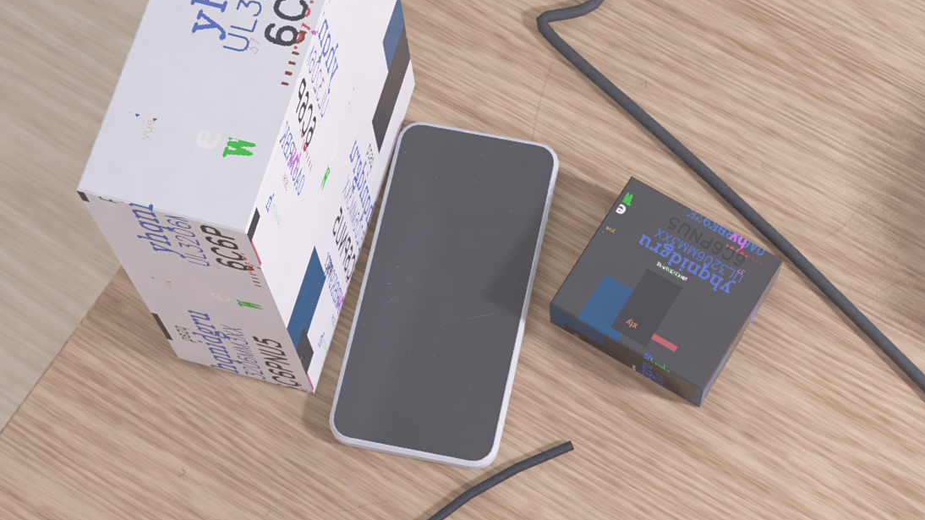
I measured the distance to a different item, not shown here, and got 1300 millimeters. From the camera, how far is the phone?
Close to 877 millimeters.

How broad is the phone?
The phone: about 74 millimeters.

